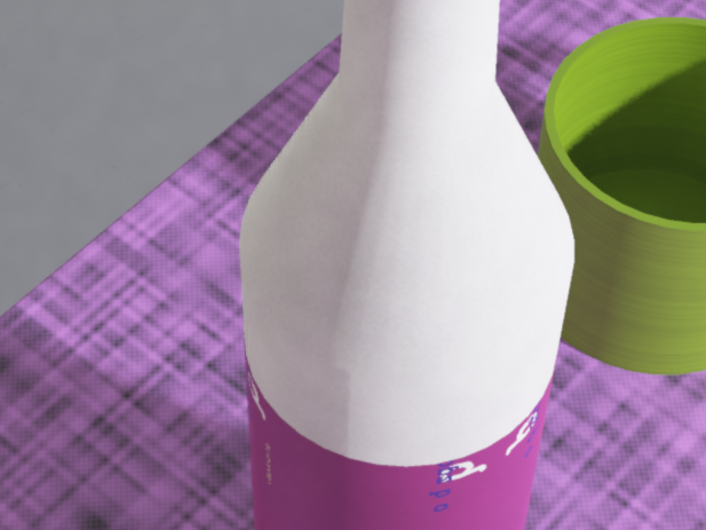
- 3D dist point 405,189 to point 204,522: 9.4 in
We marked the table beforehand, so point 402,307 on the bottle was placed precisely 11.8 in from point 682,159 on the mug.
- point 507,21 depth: 28.3 in
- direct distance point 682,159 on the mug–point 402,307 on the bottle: 11.8 in
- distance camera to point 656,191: 26.1 in
